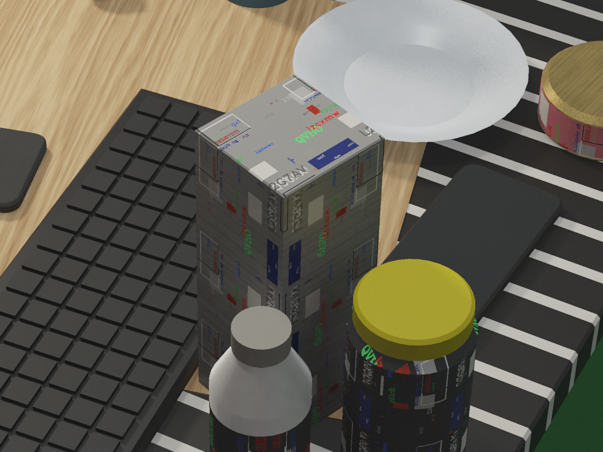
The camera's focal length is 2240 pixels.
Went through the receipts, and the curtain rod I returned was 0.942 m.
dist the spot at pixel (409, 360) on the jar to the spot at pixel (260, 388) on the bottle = 0.075 m.
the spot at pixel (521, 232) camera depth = 1.334 m.
